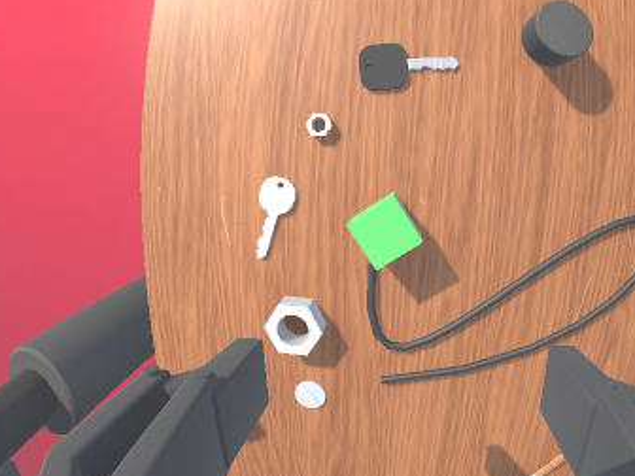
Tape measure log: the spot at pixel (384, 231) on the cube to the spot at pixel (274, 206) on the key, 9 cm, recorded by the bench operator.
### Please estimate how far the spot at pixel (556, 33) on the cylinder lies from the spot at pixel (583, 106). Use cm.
7

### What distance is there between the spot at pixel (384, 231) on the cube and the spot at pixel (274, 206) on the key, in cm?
9

